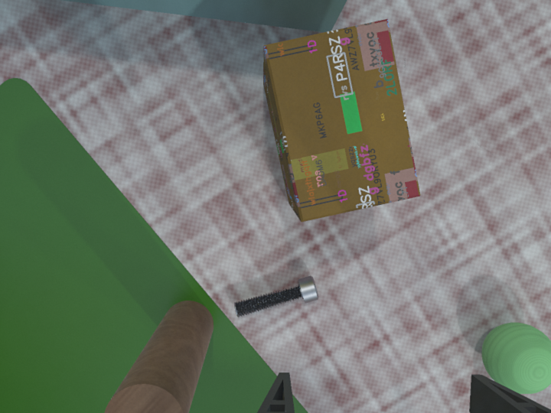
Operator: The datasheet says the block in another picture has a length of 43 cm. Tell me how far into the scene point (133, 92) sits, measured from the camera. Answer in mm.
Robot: 221 mm.
